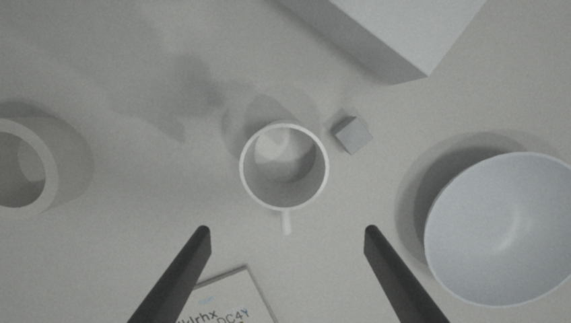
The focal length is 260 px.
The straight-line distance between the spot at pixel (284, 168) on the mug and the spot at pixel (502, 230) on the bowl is 265 mm.
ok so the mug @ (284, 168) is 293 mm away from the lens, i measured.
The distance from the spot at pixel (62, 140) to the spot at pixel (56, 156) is 22 mm.
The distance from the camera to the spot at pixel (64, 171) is 260 mm.
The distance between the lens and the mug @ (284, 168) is 293 mm.
